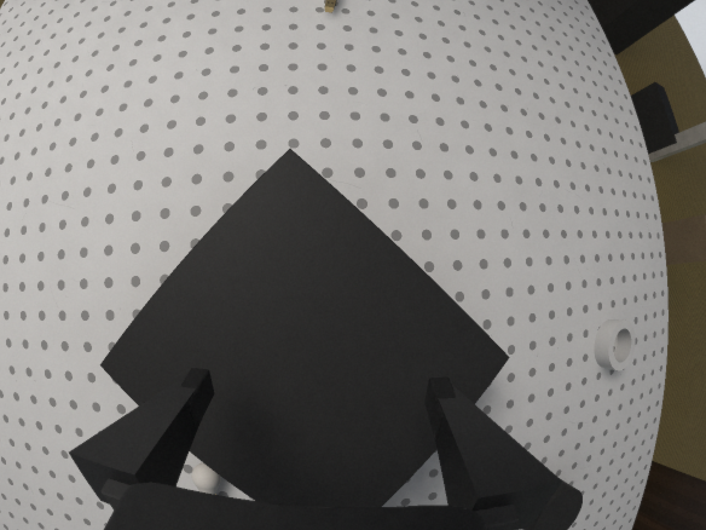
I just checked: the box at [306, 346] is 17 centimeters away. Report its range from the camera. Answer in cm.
17 centimeters
